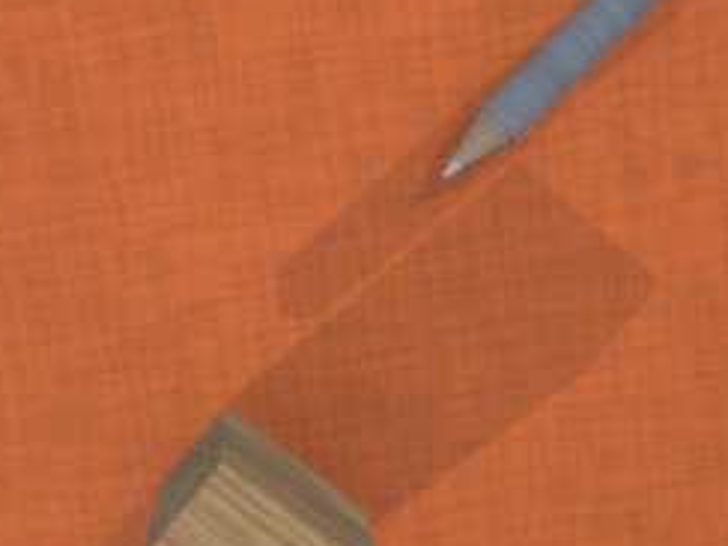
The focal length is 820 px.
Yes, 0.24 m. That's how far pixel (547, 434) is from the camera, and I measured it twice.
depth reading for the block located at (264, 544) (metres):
0.19
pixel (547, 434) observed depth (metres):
0.24
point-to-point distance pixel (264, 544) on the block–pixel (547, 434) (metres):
0.09
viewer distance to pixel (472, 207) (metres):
0.23
